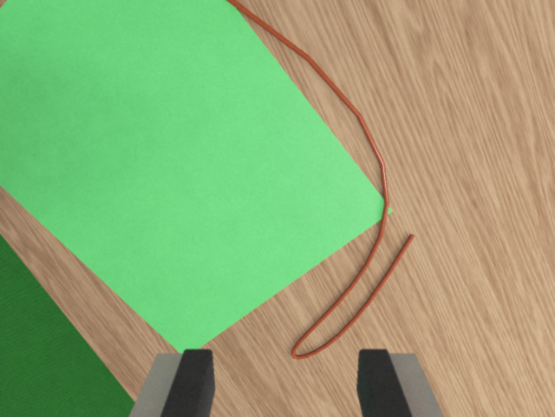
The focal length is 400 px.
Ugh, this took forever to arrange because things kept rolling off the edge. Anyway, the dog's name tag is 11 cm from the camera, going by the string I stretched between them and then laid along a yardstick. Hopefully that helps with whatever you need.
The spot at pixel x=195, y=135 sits 27 cm from the camera.
